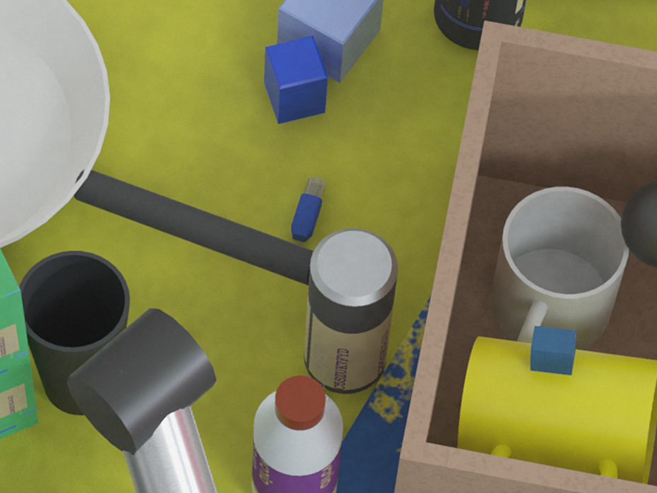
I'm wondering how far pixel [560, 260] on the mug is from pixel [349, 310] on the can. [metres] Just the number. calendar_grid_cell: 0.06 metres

0.21

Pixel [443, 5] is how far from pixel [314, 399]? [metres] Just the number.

0.36

